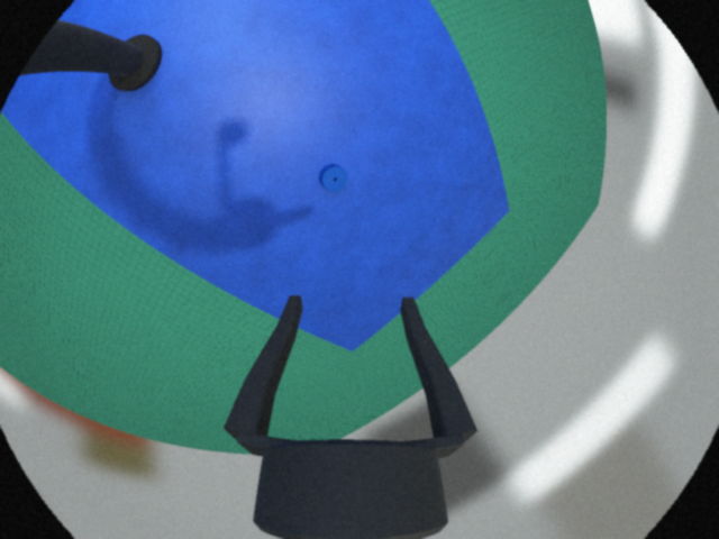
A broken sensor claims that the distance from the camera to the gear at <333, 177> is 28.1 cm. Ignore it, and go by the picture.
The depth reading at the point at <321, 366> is 233.7 cm.
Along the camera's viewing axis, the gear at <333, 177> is 38.6 cm out.
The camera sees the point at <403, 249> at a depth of 58 cm.
